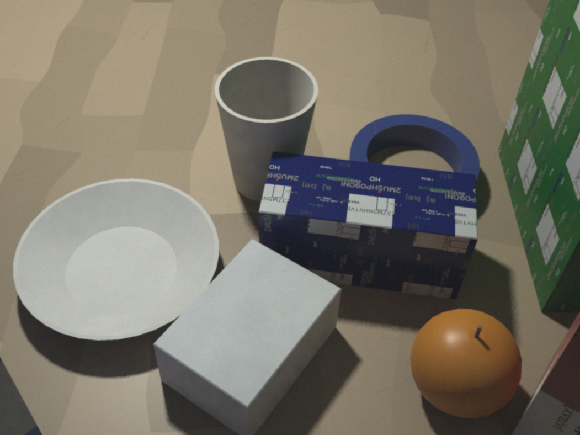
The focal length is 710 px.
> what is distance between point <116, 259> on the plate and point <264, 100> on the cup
6.7 in.
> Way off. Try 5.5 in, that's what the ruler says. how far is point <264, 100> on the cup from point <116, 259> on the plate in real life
5.5 in.
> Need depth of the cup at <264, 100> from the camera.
18.3 in.
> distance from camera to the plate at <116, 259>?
17 in.
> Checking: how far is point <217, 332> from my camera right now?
14.1 in.
